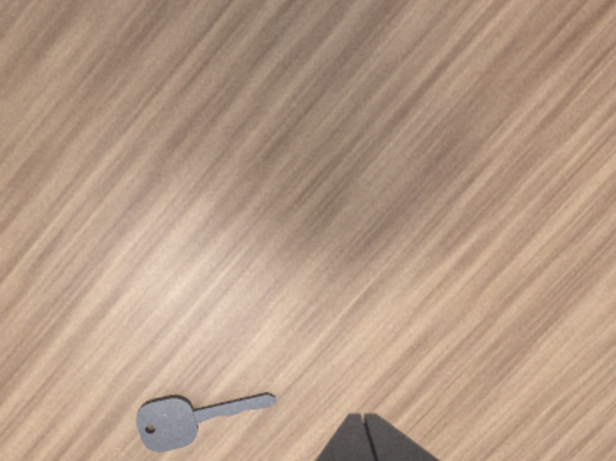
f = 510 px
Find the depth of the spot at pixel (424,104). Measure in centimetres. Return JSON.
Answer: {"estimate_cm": 19.8}
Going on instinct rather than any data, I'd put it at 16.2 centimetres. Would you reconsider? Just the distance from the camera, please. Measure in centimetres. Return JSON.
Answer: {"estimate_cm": 19.8}
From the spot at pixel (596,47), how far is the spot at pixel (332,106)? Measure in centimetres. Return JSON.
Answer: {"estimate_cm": 10.4}
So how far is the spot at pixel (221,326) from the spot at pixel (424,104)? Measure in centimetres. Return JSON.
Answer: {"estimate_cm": 11.6}
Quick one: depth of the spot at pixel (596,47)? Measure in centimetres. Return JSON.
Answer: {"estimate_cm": 20.3}
